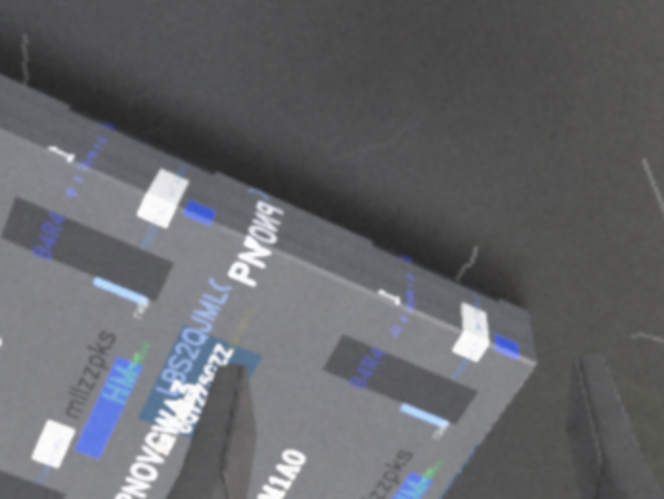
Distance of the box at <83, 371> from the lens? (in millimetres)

225 mm

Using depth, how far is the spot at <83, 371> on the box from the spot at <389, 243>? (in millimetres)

77 mm

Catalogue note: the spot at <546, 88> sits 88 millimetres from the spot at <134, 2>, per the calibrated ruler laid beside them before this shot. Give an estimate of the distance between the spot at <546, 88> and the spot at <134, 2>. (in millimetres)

88 mm

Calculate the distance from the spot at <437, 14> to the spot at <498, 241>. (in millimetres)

56 mm

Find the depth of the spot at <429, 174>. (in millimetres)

209 mm

